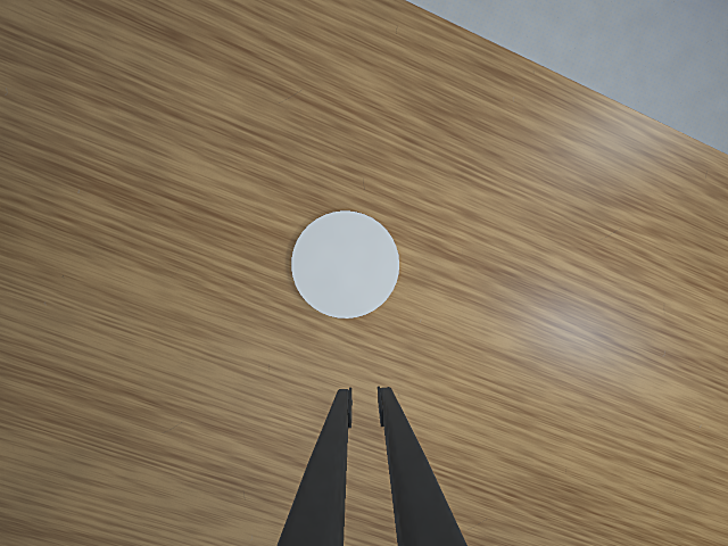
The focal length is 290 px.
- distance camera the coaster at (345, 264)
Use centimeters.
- About 23.2 cm
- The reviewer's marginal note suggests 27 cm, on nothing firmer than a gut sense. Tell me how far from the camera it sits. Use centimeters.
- About 23.2 cm
